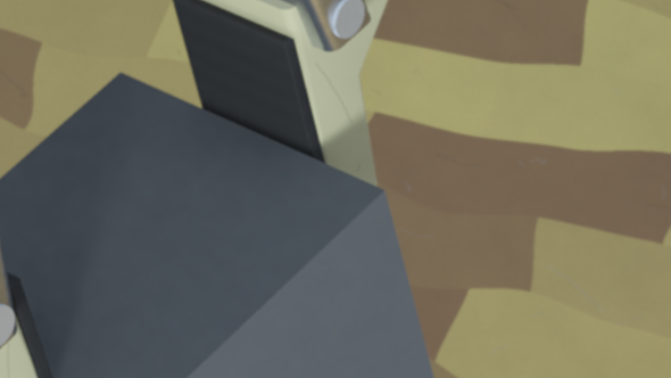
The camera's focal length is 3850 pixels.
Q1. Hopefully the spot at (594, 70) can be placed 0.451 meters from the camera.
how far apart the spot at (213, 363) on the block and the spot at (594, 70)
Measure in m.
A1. 0.521 meters

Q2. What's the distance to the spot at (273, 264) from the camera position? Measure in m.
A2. 0.398 meters

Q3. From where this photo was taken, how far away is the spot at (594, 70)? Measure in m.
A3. 0.904 meters

